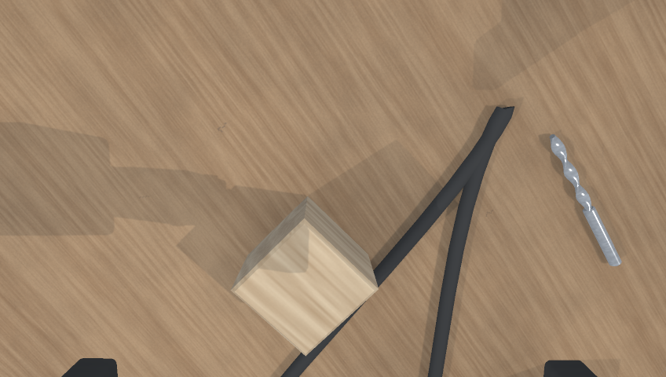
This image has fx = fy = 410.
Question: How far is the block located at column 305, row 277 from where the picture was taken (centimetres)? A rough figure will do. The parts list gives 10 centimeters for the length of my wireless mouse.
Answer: 16 centimeters.

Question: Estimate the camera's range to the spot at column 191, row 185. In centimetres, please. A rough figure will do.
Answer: 19 centimeters.

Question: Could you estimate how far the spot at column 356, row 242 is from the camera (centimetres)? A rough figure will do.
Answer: 20 centimeters.

